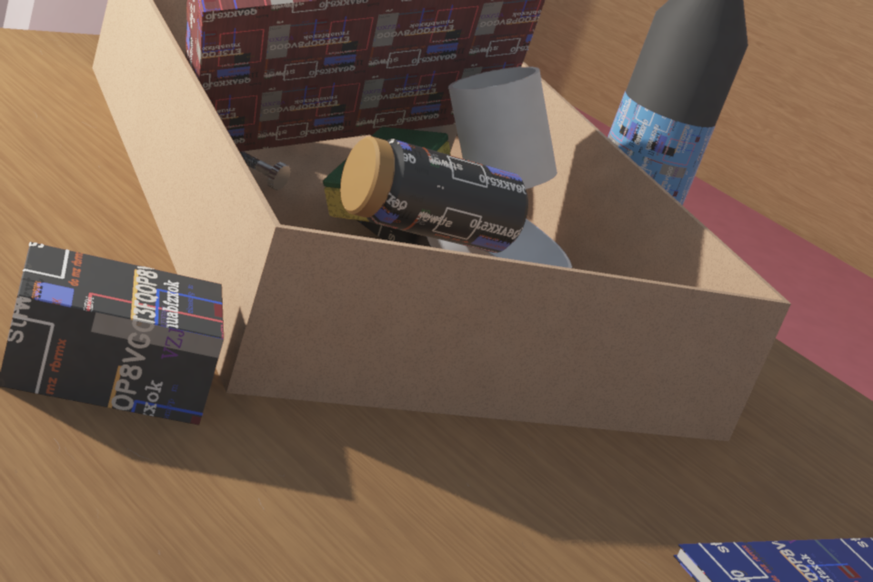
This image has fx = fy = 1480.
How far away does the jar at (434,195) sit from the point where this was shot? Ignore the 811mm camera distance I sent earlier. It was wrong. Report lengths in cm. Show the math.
Real span ≈ 5.9 cm
Edge pixels: (423, 234), (445, 154)
Apparent span = √((445 − 423)² + (234 − 154)²) = 83 px
Depth = focal length × real span / apparent span = 1480 × 5.9 / 83 = 105.2 cm
